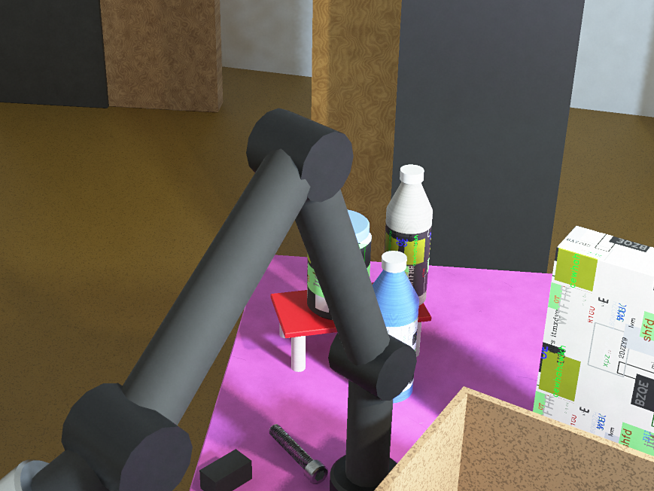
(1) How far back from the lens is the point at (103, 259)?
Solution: 322.5cm
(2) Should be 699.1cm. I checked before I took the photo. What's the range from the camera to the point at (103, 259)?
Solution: 699.1cm
